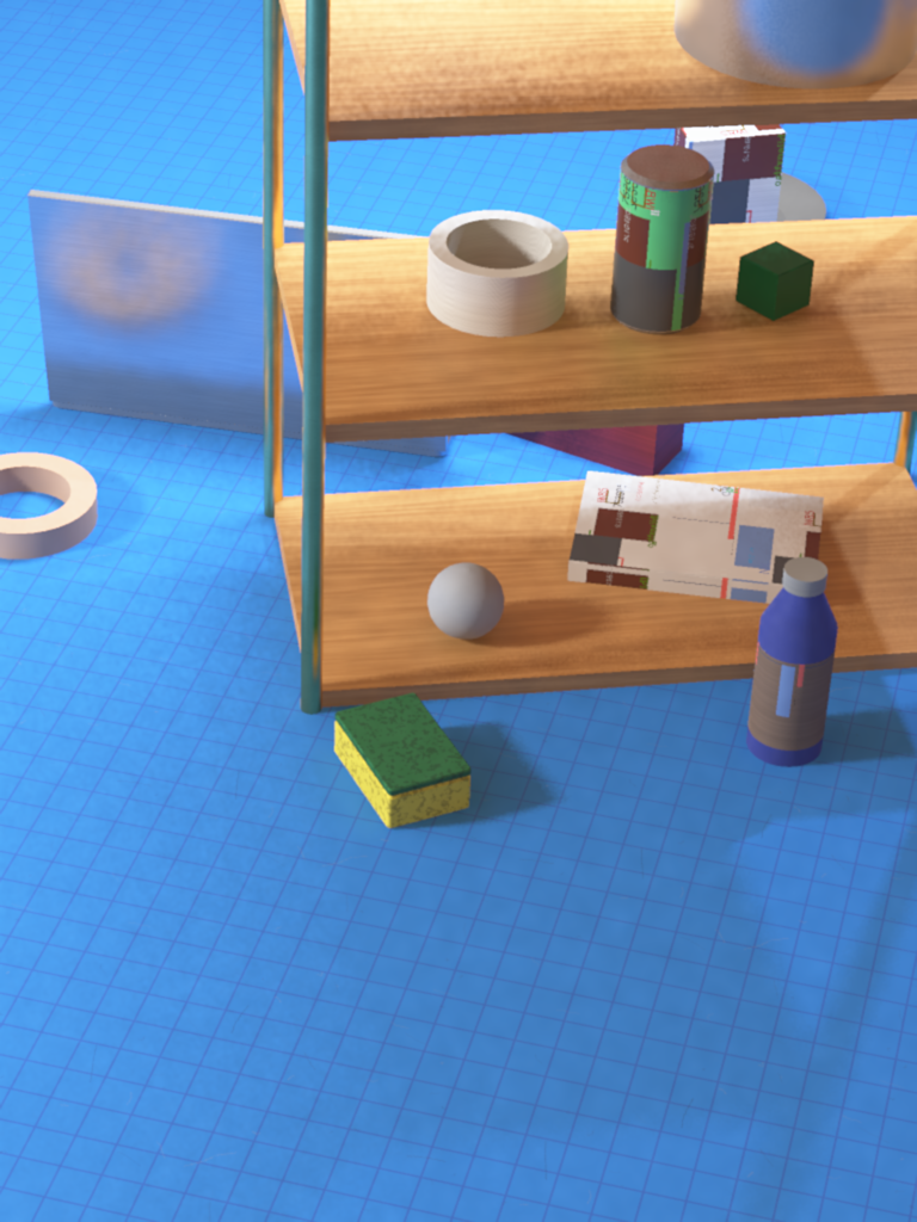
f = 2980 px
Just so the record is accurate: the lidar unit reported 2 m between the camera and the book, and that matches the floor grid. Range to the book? 2 m
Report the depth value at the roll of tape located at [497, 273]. 1.83 m
